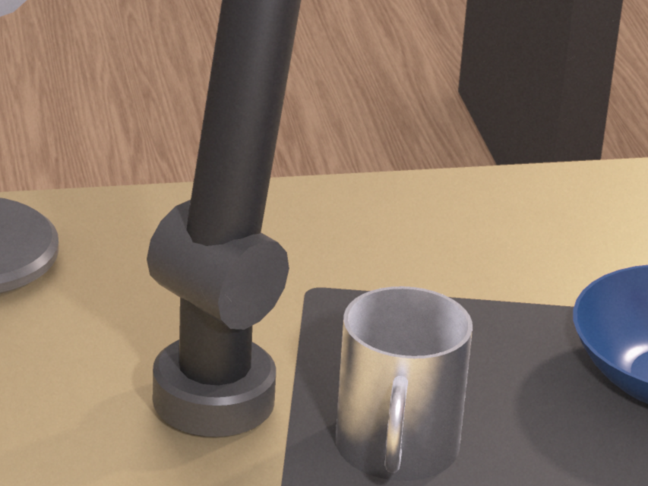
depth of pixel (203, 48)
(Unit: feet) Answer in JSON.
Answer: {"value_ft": 11.8}
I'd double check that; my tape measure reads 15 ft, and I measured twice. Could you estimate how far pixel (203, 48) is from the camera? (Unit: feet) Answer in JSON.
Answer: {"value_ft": 15}
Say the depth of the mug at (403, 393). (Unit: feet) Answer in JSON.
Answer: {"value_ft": 5.9}
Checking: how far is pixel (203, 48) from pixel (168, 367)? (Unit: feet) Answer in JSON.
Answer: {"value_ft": 8.9}
